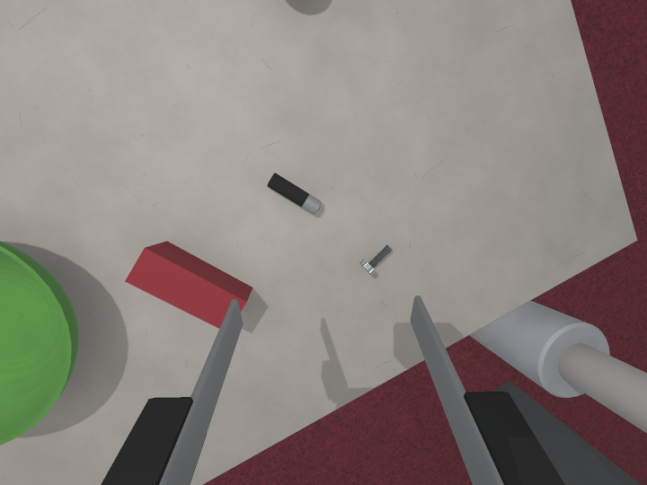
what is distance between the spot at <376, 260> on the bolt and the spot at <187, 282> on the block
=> 6.6 inches.
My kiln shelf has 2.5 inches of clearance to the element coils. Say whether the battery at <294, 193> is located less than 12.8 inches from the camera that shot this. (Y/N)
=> Y.
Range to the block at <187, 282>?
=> 8.6 inches.
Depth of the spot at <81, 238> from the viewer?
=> 9.5 inches.
